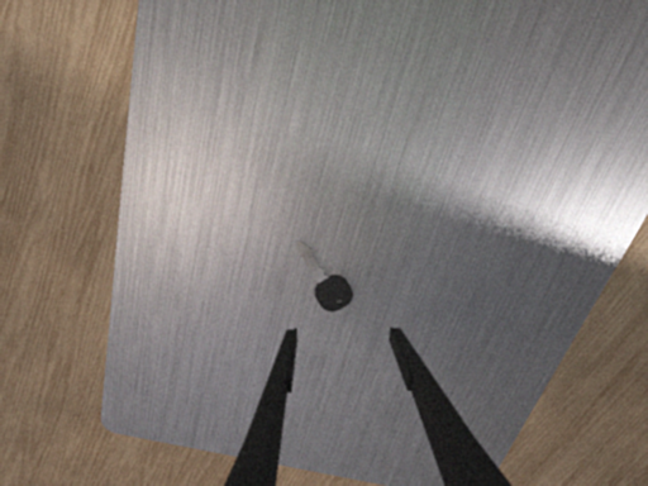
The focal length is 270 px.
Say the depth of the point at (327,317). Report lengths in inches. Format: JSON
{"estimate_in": 8}
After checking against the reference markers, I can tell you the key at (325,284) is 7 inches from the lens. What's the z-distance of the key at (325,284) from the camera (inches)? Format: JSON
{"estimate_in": 7}
